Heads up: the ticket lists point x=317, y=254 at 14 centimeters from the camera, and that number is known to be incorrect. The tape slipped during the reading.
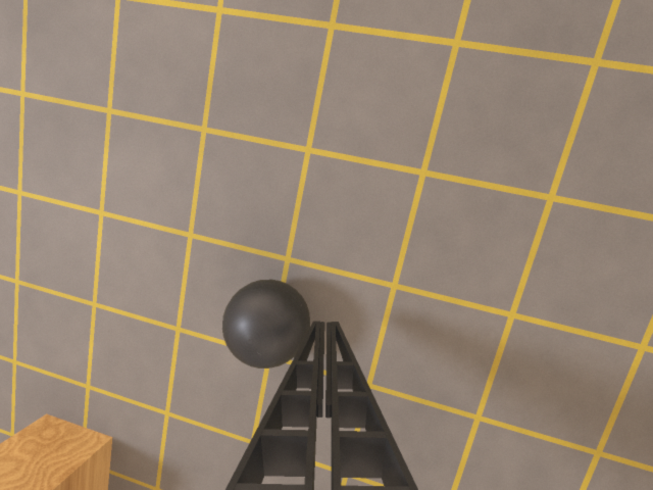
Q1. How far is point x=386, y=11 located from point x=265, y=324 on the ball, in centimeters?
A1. 14.8

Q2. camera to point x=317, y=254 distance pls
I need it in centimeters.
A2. 16.6

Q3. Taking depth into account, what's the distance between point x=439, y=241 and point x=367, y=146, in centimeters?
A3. 5.7

